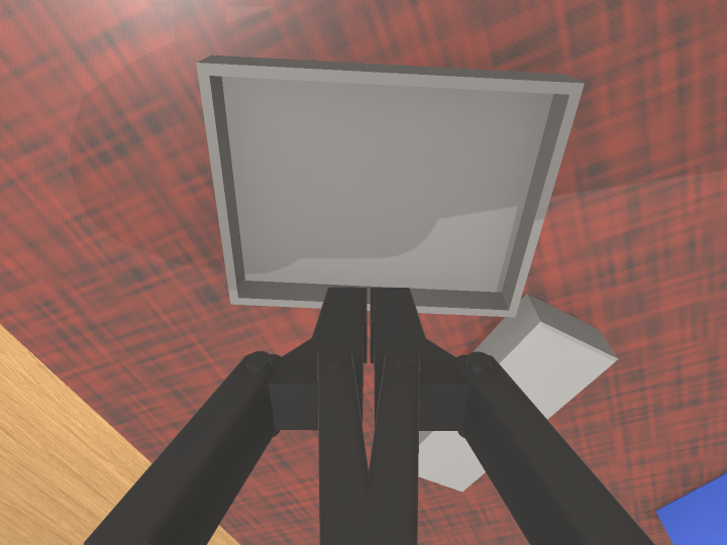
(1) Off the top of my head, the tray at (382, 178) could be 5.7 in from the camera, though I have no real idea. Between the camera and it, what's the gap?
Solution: Depth: 6.5 in.
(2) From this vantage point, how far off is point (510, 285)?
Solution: Approximately 7.1 in.
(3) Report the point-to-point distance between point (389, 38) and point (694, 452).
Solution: roughly 10.7 in
